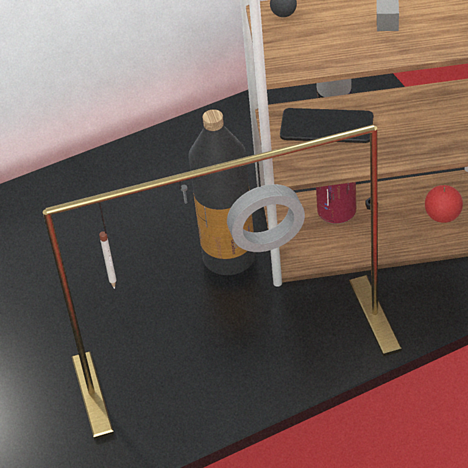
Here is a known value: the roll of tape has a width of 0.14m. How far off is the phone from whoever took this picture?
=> 2.99m
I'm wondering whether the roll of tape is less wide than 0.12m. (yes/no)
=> No
